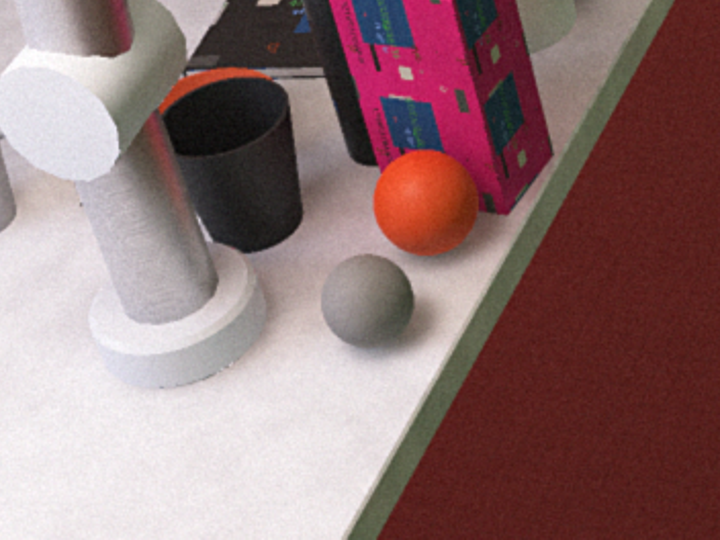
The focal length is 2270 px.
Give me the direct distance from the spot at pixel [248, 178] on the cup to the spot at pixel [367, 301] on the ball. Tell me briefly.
0.5 feet or so.
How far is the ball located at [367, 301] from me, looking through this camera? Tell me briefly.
Around 4.4 feet.
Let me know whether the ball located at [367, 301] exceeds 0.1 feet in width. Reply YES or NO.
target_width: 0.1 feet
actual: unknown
YES
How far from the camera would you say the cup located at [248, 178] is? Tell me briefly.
Approximately 4.8 feet.
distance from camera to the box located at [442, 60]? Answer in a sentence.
It's 4.6 feet away.
